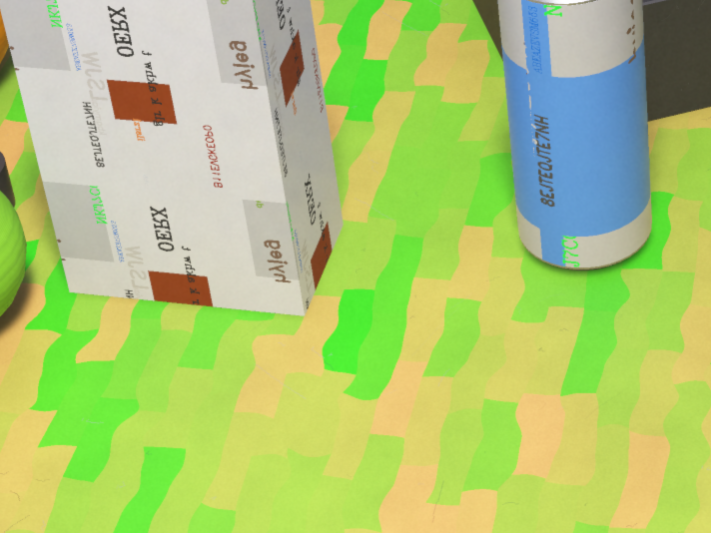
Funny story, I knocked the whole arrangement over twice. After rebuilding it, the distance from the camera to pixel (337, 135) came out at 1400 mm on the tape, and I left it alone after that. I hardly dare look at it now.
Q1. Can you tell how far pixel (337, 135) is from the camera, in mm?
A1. 1400 mm

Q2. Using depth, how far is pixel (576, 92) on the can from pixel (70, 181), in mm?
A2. About 264 mm

